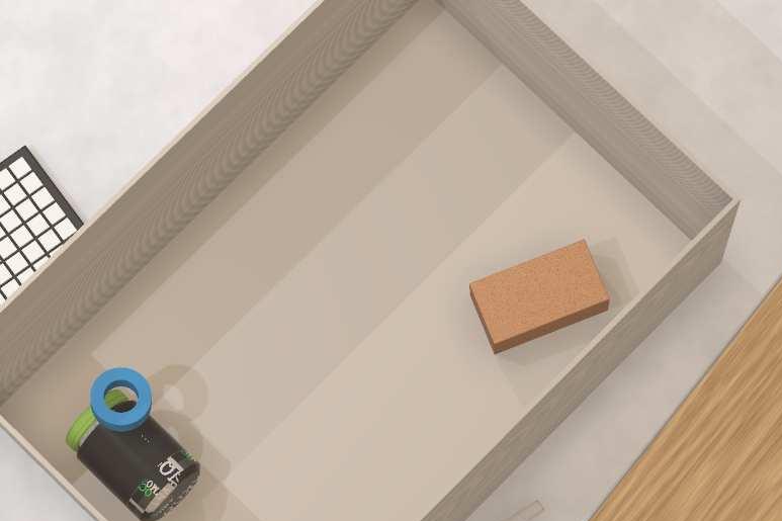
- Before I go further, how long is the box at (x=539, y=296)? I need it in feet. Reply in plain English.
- I'd say 0.4 feet.
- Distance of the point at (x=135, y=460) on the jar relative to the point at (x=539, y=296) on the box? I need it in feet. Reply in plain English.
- Around 1.3 feet, point to point.
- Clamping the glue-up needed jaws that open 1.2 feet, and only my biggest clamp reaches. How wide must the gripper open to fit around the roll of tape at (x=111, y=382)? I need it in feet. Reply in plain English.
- Something like 0.2 feet.
